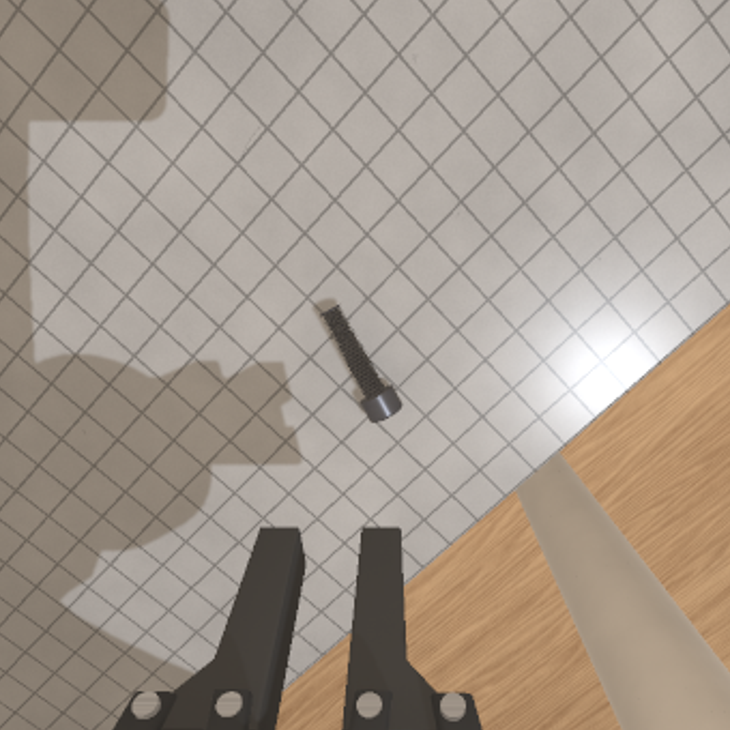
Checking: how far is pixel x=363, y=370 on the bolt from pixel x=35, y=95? 6.1 in.
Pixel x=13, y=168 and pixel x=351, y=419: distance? 6.3 in.
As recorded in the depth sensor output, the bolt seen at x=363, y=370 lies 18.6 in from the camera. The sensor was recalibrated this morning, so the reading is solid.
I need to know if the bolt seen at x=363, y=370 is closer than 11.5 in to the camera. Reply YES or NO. NO.
